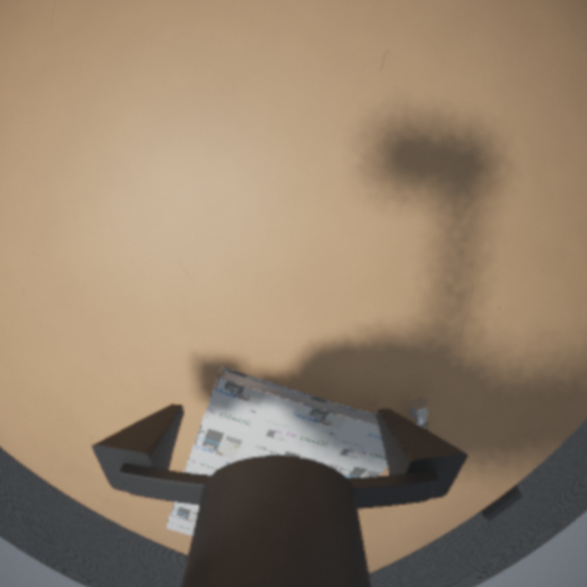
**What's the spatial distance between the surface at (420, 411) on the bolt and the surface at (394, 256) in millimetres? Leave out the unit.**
104

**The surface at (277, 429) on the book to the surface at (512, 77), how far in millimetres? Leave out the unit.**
265

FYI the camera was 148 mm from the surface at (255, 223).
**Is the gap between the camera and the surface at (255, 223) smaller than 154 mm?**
yes

